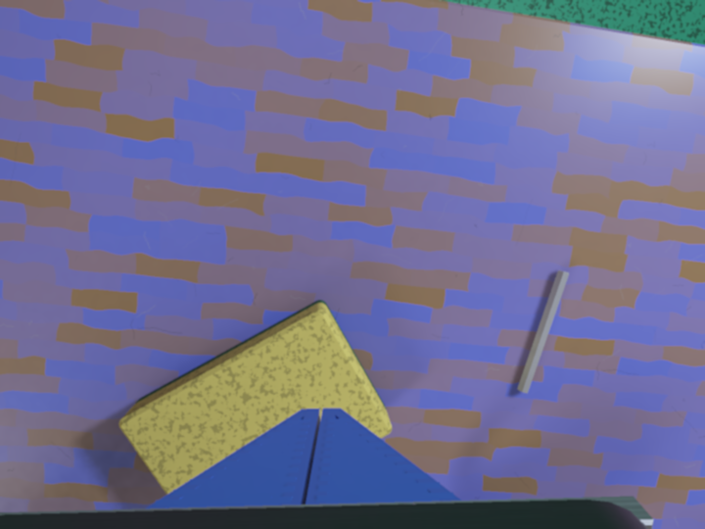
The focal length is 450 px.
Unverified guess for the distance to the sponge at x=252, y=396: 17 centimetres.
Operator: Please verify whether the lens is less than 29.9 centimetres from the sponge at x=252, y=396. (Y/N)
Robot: Y
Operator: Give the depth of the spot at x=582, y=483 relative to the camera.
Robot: 26.7 centimetres
